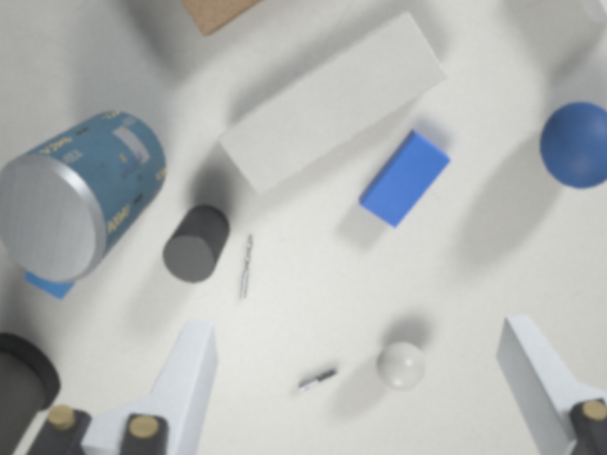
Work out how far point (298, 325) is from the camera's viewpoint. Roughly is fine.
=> 38 centimeters
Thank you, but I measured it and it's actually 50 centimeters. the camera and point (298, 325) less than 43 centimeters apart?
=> no
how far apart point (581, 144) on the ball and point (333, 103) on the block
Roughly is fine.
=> 20 centimeters
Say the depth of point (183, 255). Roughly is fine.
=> 40 centimeters
